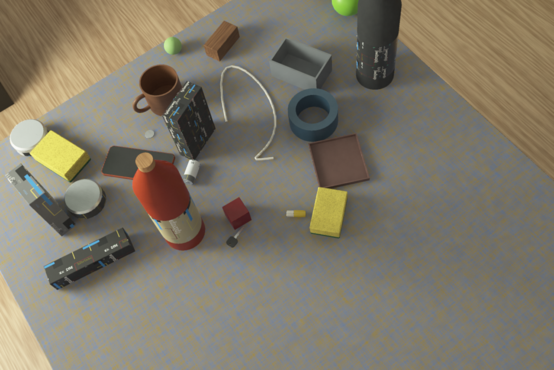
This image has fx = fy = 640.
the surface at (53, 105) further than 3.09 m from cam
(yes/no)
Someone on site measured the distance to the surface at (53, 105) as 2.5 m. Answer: No.
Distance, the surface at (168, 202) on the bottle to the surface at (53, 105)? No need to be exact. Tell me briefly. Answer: It comes to 1.58 m.
